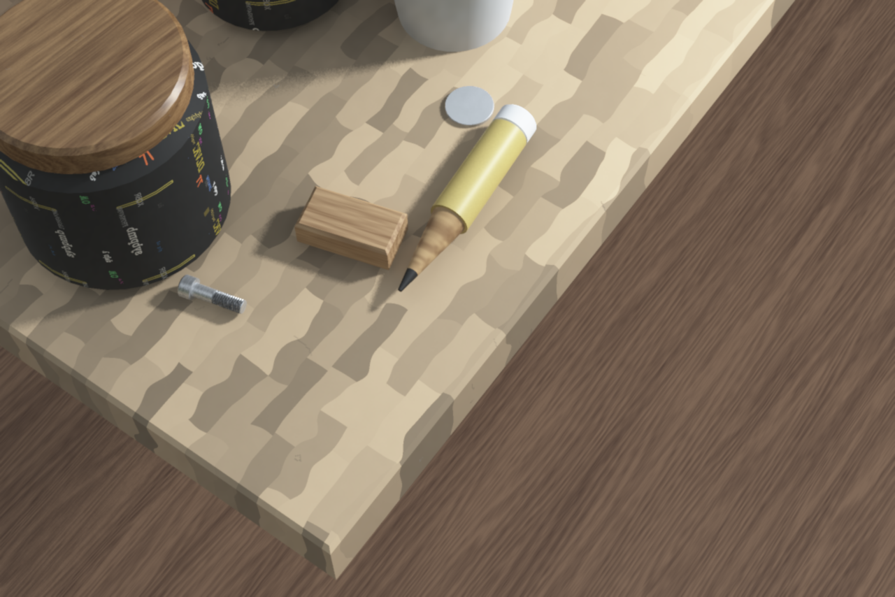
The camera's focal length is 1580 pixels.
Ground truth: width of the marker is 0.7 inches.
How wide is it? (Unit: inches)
0.7 inches
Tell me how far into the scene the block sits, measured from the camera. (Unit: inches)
approximately 26.1 inches
